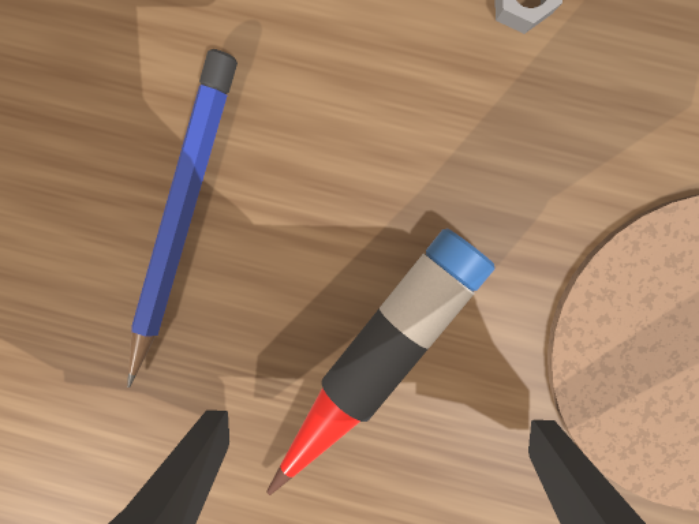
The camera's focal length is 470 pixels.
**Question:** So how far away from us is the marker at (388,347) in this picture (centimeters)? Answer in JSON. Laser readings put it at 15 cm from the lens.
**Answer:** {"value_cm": 15}

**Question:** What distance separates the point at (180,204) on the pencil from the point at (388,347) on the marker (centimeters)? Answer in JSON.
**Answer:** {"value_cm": 8.4}

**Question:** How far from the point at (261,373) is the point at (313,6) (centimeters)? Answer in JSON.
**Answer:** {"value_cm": 12.9}

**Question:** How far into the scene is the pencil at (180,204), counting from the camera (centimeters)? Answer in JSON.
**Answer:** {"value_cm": 16}

